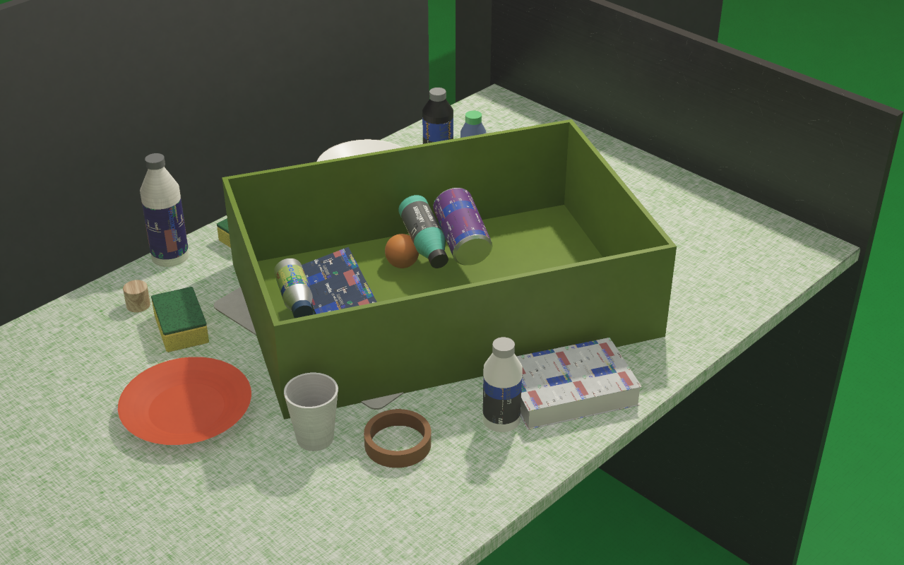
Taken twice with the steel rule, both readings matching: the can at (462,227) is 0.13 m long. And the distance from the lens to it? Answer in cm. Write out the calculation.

Real span ~ 13.0 cm (from the question)
Edge pixels: (446, 191), (478, 262)
Apparent span = sqrt((478 - 446)**2 + (262 - 191)**2) = 78 px
Focal length ~ 1280 px
Distance from the camera = focal length * real span / apparent span = 1280 * 13.0 / 78 = 213.3 cm
